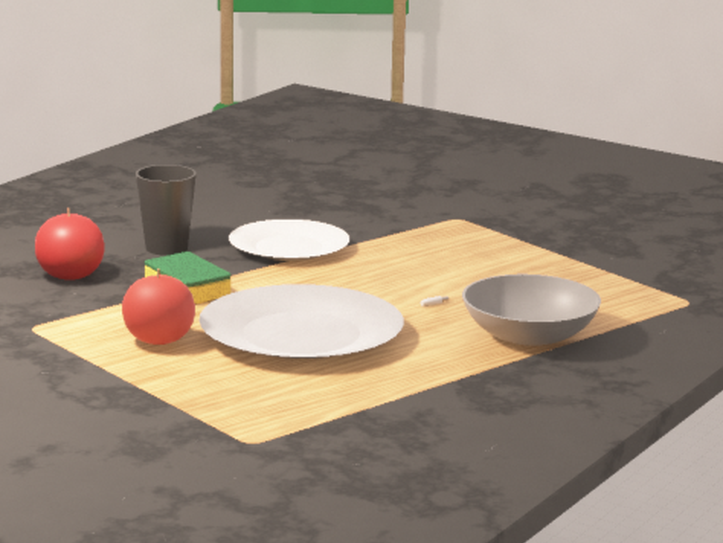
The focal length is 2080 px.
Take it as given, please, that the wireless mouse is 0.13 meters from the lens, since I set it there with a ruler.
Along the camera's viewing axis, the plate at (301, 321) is 2.31 meters out.
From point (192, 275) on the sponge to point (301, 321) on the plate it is 0.15 meters.
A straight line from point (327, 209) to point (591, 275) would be 0.4 meters long.
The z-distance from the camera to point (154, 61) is 4.94 meters.
